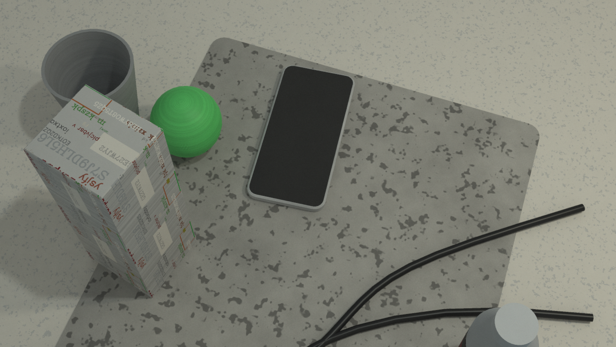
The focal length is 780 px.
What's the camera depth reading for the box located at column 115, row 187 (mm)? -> Estimated at 524 millimetres.
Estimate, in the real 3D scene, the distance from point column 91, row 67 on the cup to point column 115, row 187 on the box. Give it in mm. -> It's about 256 millimetres.
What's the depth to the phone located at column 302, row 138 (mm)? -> I'd estimate 752 millimetres.
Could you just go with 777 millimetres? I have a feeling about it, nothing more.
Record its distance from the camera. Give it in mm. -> It's 752 millimetres away.
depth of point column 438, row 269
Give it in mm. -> Approximately 696 millimetres.
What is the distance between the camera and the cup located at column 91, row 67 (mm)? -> About 742 millimetres.
